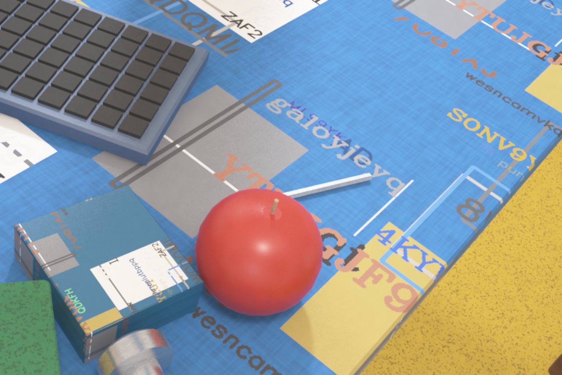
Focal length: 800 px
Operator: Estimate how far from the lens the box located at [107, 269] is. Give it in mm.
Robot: 434
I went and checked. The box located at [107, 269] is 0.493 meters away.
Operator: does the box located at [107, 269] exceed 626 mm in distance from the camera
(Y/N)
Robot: N
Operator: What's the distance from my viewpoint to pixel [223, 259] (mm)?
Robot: 488
